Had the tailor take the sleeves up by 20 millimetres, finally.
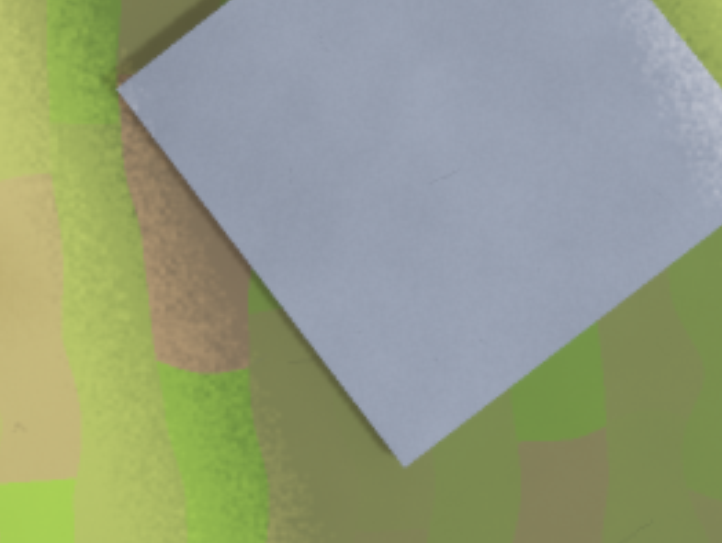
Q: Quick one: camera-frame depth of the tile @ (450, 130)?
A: approx. 226 millimetres
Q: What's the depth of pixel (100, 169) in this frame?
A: approx. 235 millimetres
